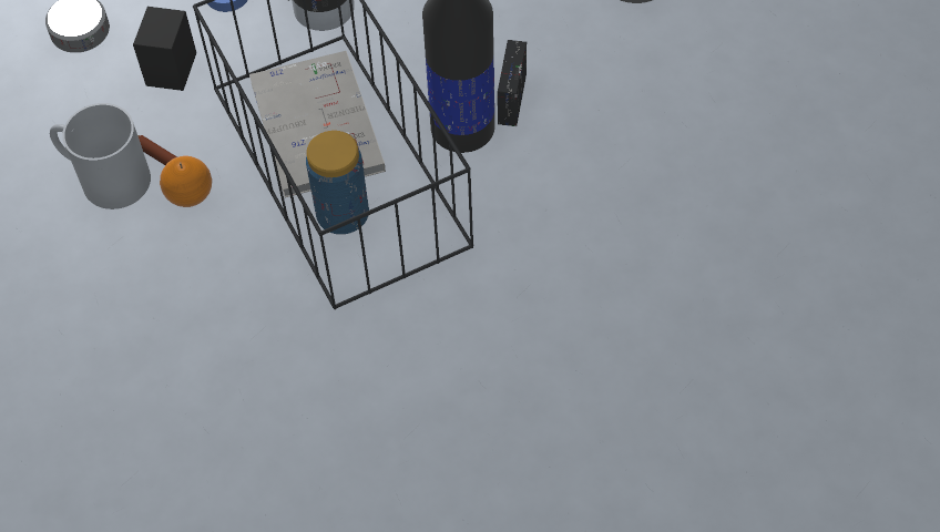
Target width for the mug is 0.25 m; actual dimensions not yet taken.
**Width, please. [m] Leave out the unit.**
0.09

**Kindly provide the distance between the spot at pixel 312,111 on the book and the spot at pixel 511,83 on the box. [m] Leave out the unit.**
0.28

